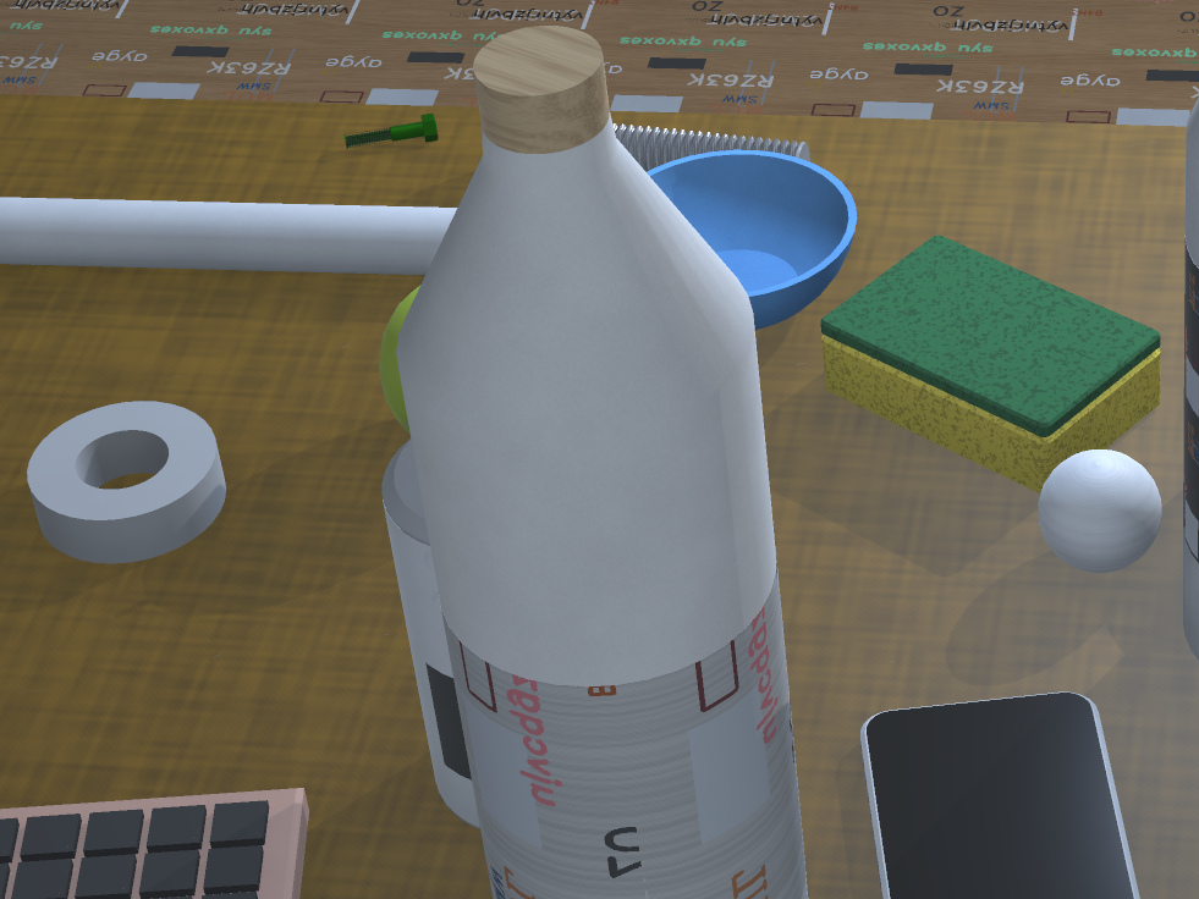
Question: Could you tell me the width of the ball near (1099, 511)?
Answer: 1.5 inches

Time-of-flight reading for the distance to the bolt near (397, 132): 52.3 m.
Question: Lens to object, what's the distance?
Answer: 52.3 m can't be right. It looks like about 52.3 inches.

